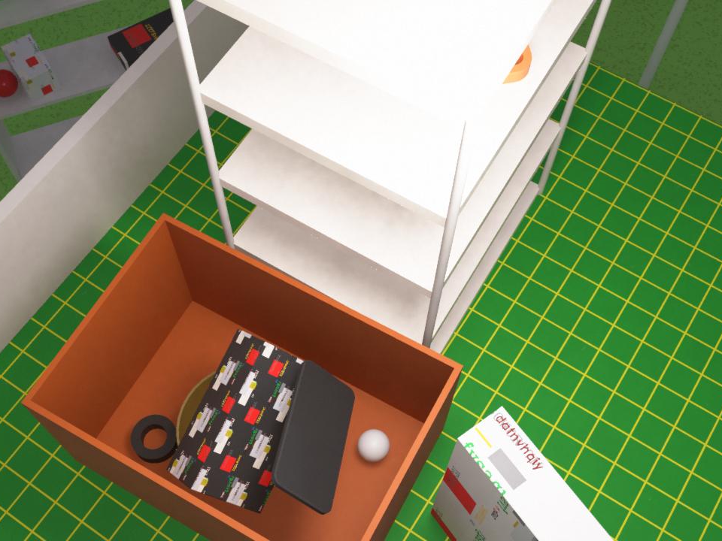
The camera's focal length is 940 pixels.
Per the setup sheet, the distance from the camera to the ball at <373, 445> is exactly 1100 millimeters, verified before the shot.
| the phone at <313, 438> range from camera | 957 millimeters |
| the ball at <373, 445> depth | 1100 millimeters |
